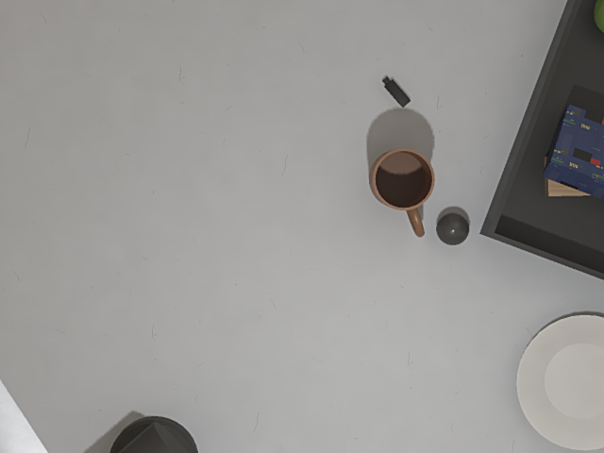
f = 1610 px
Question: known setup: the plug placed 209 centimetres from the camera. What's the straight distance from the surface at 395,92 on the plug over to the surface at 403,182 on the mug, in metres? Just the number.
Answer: 0.12

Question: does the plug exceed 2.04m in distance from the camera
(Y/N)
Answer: Y

